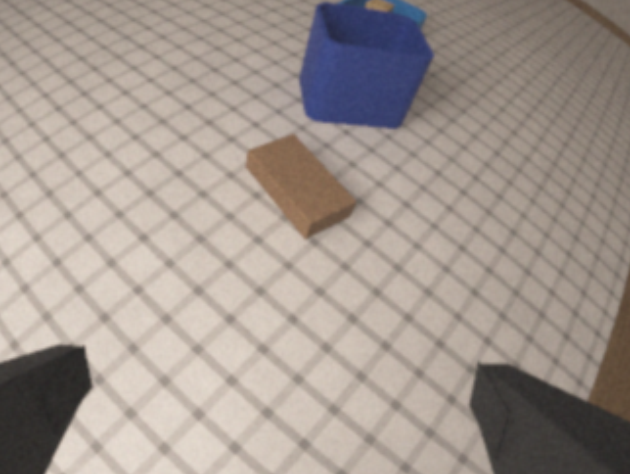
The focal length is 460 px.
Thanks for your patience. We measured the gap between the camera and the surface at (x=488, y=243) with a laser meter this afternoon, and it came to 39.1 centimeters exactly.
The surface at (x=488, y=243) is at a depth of 39.1 centimeters.
